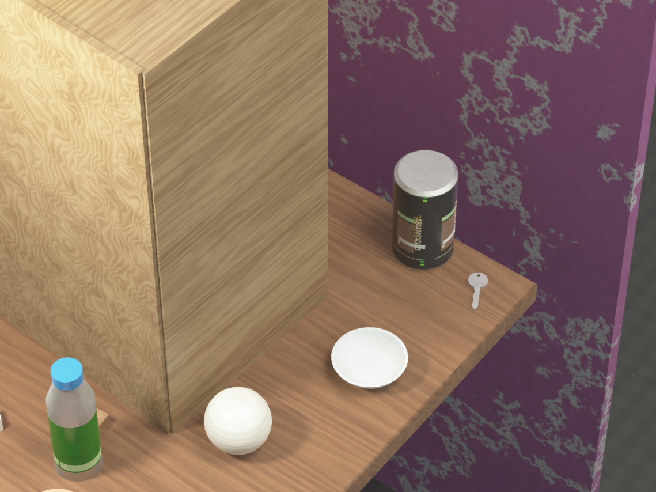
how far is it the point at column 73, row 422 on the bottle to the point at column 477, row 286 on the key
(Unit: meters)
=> 0.48
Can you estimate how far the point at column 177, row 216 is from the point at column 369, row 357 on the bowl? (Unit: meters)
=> 0.36
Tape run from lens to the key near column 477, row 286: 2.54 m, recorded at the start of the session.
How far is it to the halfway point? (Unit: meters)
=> 1.27
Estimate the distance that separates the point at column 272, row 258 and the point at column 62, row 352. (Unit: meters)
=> 0.25
